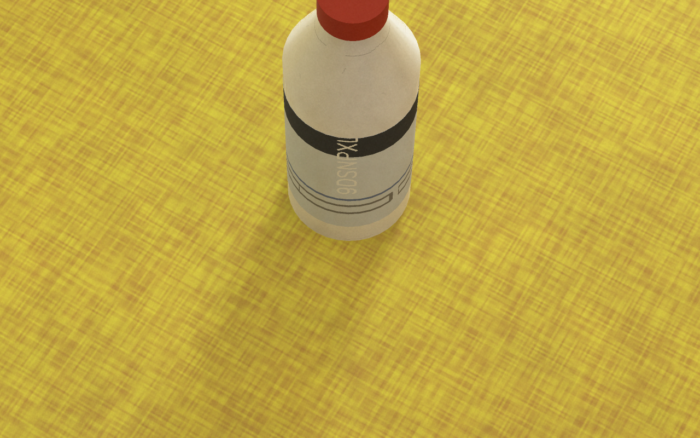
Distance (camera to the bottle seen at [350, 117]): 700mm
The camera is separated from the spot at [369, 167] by 737mm.
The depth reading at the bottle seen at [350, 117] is 700mm.
